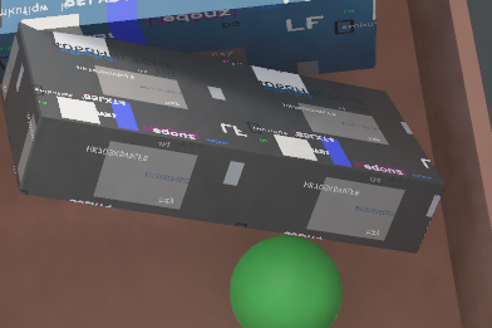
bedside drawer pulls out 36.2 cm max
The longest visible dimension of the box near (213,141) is 19.7 cm.
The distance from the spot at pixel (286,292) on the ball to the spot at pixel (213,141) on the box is 11.1 cm.
